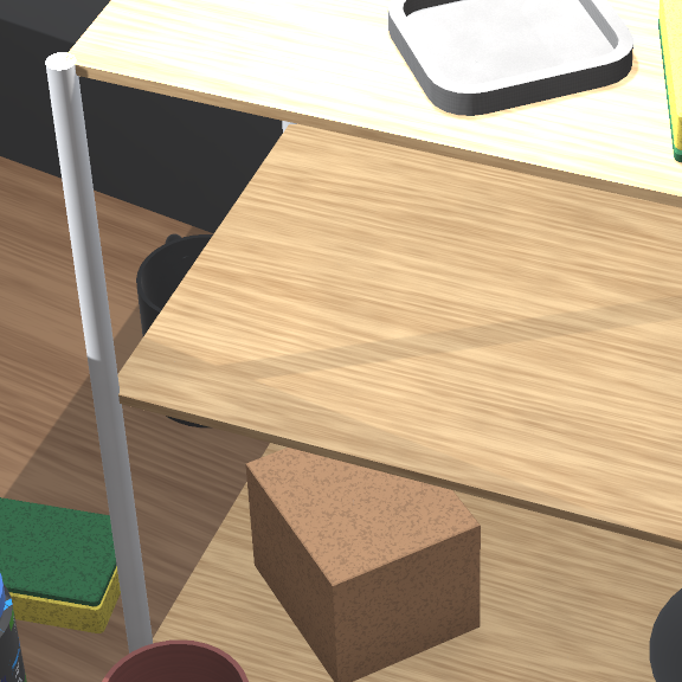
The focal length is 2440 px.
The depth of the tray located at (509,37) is 116 centimeters.
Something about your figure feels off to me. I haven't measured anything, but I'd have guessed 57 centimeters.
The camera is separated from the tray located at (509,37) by 116 centimeters.
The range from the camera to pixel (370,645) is 142 centimeters.
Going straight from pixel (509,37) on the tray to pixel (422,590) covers 38 centimeters.
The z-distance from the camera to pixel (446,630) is 144 centimeters.
